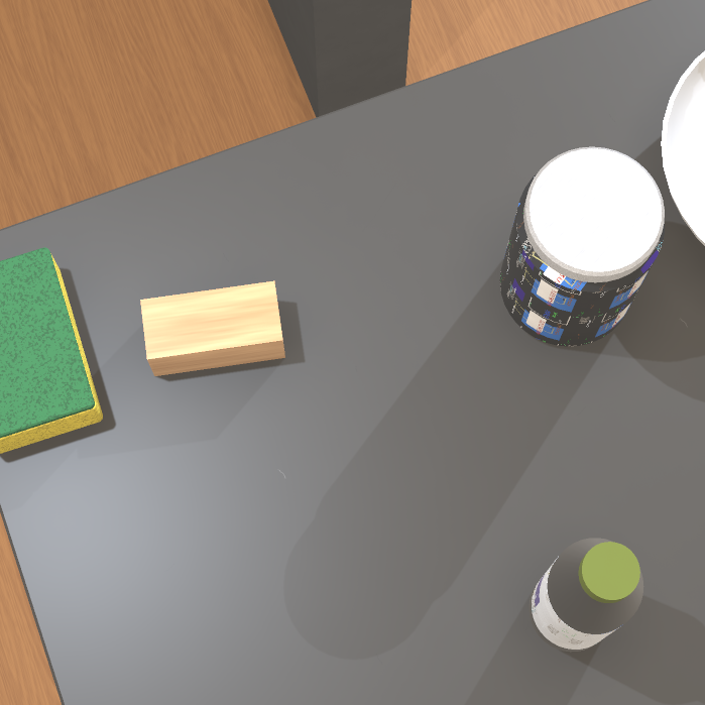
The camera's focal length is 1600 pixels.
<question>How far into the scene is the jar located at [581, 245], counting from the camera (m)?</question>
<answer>0.906 m</answer>
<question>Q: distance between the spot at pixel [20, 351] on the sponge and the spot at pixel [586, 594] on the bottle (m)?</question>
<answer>0.38 m</answer>
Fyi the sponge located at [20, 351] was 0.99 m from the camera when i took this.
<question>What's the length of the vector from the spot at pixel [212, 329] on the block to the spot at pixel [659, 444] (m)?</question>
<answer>0.29 m</answer>
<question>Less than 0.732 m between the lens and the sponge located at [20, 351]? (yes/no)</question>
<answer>No</answer>
